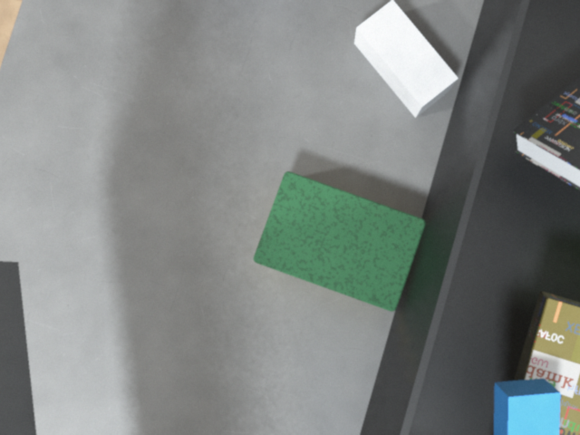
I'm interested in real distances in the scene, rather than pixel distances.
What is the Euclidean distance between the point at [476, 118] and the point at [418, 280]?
11.6cm
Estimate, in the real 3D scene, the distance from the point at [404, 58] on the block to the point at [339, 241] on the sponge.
15cm
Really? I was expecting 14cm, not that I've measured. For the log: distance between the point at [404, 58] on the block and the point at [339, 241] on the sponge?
15cm
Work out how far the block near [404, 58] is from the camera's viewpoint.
50.4cm
